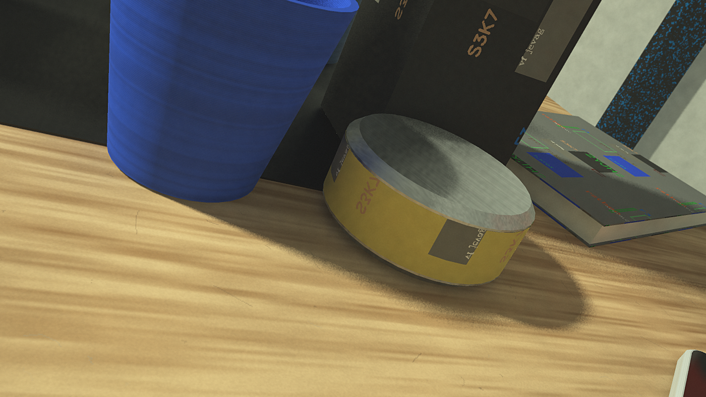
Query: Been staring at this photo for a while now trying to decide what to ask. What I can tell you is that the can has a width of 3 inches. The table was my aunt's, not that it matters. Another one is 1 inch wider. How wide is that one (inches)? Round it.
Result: That would be 4 inches.
